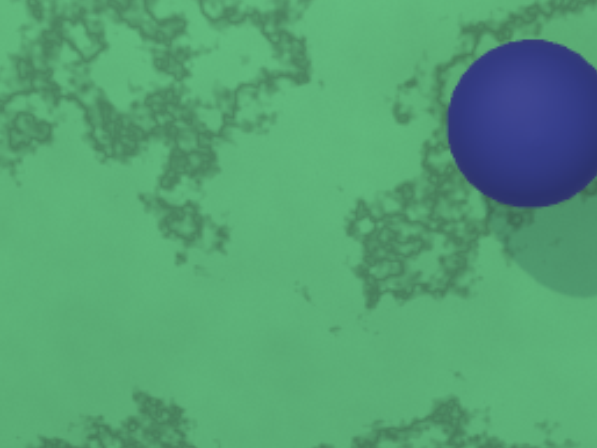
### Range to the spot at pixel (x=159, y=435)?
31.7 centimeters

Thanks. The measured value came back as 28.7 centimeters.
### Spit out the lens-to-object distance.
28.7 centimeters

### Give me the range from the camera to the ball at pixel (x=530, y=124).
20.9 centimeters

